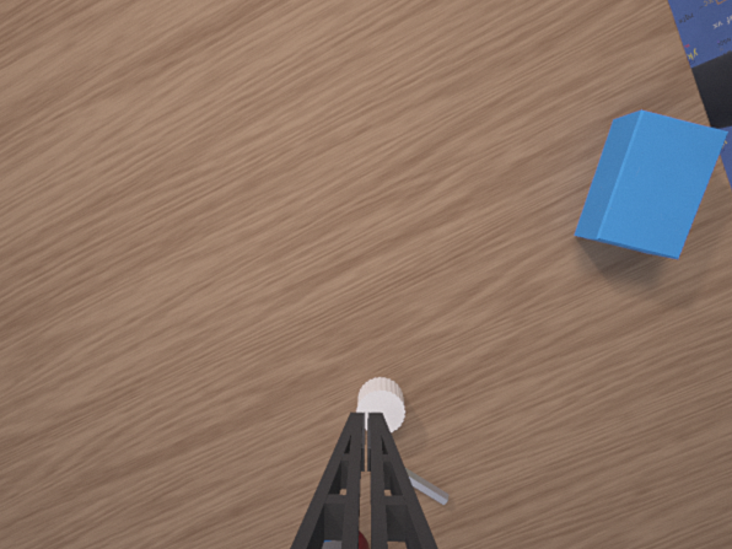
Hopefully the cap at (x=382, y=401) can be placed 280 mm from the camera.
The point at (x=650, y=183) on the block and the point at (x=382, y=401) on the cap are 174 mm apart.
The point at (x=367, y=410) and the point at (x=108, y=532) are 200 mm apart.
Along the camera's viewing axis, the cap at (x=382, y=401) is 236 mm out.
